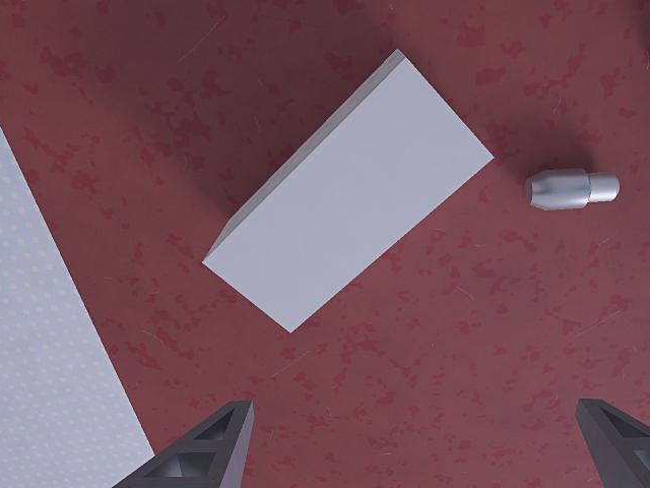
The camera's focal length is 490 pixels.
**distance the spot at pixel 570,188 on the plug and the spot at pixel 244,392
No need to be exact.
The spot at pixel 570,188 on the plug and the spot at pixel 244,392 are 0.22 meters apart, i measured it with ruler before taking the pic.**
I'll go with the given 0.22 meters.

